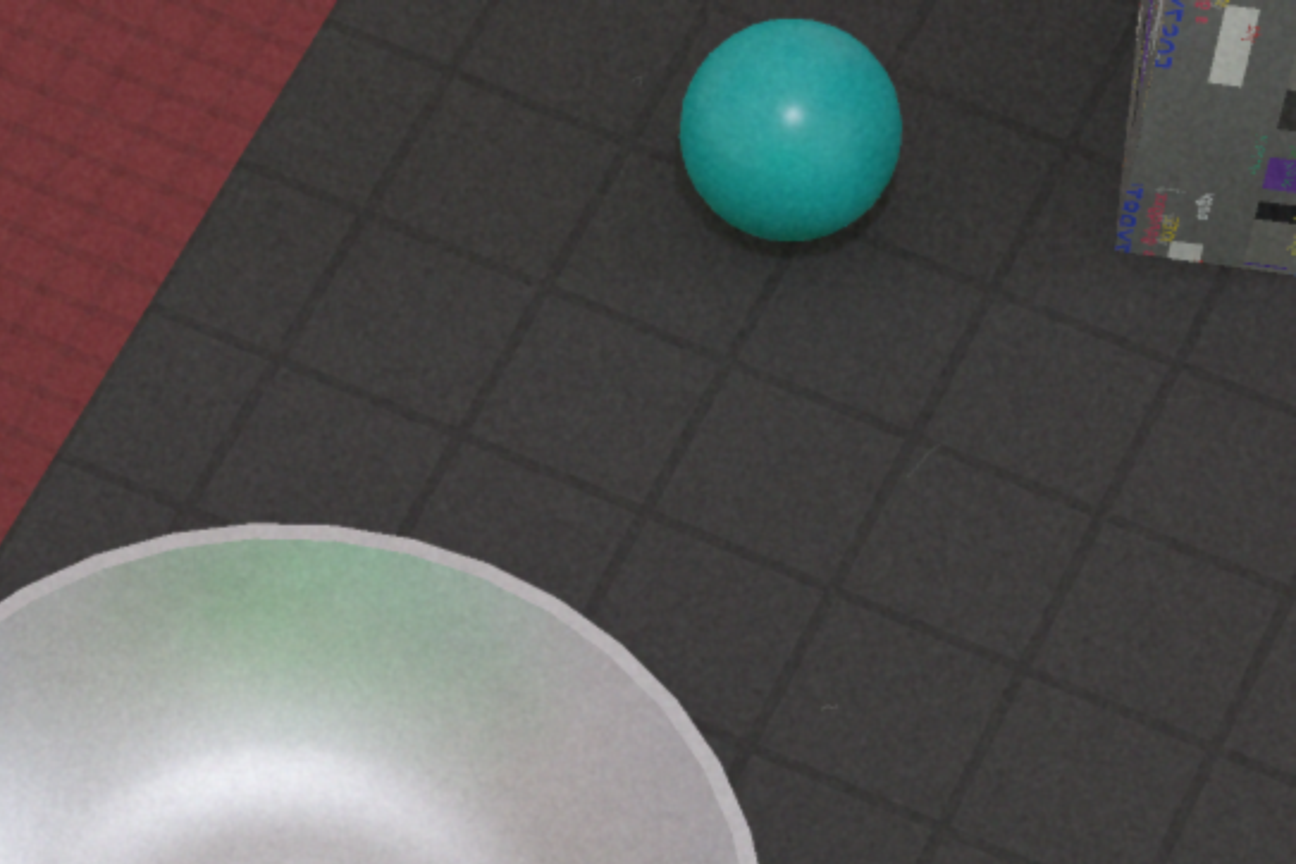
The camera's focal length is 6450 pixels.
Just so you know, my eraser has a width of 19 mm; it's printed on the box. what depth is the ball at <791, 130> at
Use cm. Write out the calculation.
Physical size ≈ 3.9 cm
Endpoints: (681, 130), (900, 130)
Size in the image = 900 − 681 = 219 px
Depth = focal length × physical size ÷ size in the image = 6450 × 3.9 ÷ 219 = 114.9 cm
